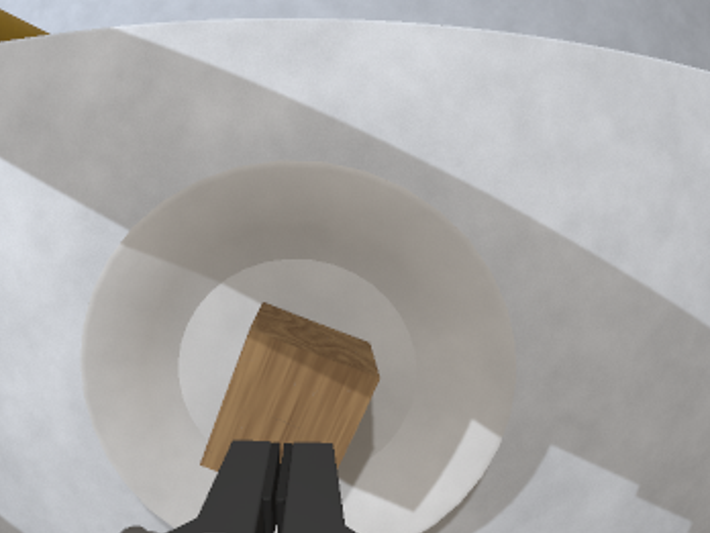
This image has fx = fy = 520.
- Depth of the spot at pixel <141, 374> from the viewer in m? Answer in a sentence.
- I'd say 0.232 m.
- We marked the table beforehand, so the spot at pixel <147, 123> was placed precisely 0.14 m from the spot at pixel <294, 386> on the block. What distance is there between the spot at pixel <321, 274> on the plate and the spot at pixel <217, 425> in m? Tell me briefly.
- 0.083 m
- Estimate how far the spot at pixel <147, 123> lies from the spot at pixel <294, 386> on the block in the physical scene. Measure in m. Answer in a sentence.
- I get 0.14 m.
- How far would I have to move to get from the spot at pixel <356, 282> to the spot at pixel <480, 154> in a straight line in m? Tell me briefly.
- 0.085 m
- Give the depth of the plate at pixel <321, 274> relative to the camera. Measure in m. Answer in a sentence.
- The camera is 0.24 m from the plate at pixel <321, 274>.
